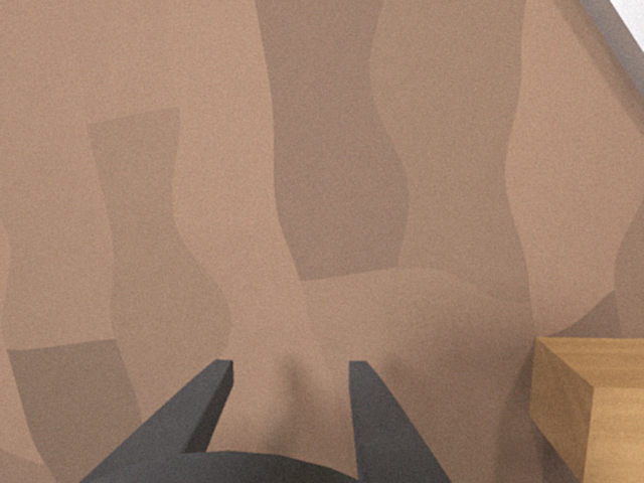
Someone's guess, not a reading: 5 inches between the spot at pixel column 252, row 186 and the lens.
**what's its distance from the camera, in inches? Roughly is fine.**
7

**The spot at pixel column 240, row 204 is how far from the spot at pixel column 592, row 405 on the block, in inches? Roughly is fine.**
6

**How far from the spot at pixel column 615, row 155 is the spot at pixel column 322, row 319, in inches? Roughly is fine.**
5

